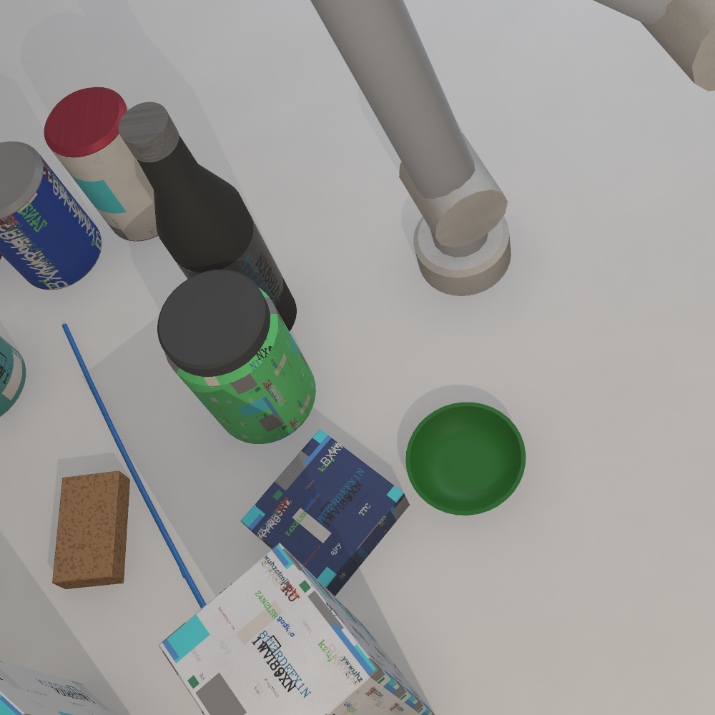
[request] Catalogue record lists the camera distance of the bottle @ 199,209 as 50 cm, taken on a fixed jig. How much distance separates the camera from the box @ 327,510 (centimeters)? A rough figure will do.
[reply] Approximately 54 cm
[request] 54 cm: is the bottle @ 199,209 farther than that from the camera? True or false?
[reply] False
